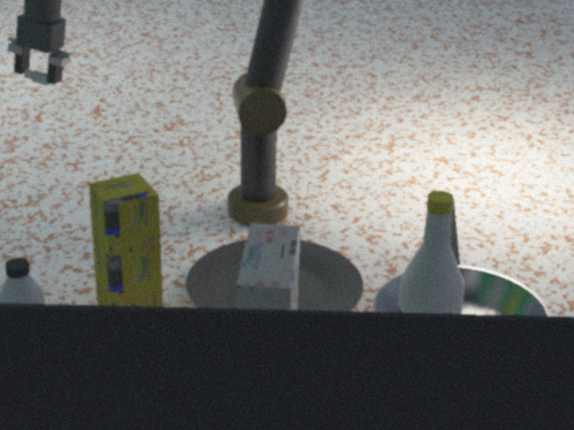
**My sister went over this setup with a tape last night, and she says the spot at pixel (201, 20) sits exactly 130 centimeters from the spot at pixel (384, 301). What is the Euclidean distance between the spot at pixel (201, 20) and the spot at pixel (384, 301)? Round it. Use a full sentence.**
The direct distance between the spot at pixel (201, 20) and the spot at pixel (384, 301) works out to 130 centimeters.

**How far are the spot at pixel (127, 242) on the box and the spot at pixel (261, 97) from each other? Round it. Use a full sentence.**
From the spot at pixel (127, 242) on the box to the spot at pixel (261, 97) it is 36 centimeters.

